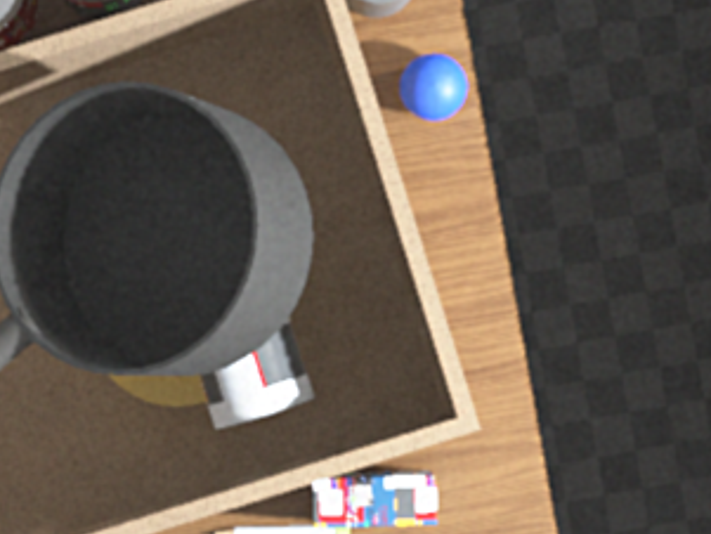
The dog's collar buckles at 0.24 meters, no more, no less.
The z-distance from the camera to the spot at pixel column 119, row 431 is 1.95 meters.
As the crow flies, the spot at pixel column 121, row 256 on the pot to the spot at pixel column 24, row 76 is 0.13 meters.
